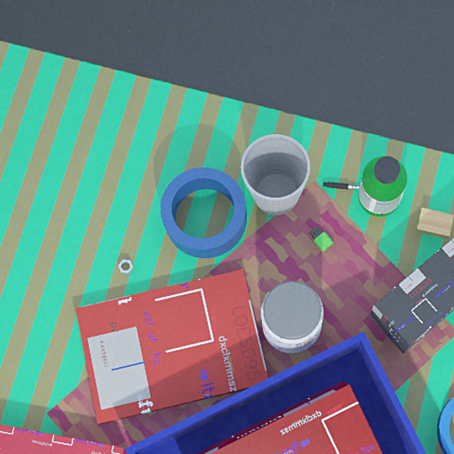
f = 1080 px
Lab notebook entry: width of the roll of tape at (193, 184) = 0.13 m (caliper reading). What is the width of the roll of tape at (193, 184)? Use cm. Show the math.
True size ≈ 13.0 cm (from the question)
There's nothing to calculate: the width is 13.0 cm.
